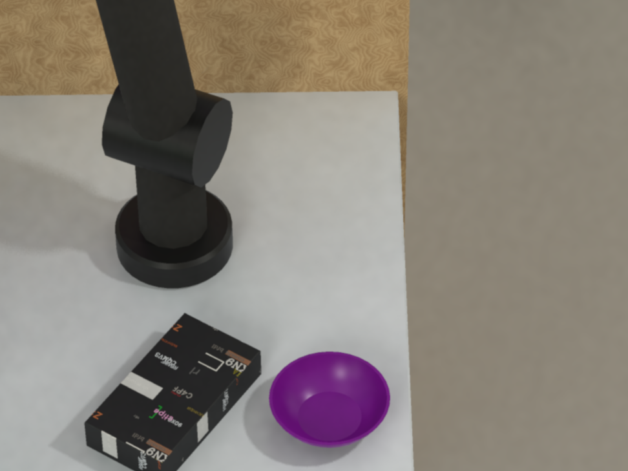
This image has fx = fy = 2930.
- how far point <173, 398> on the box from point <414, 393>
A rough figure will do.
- 3 feet
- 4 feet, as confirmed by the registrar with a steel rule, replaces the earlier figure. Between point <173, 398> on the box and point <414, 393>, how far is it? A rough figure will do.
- 4 feet
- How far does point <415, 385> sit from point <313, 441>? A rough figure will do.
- 4 feet
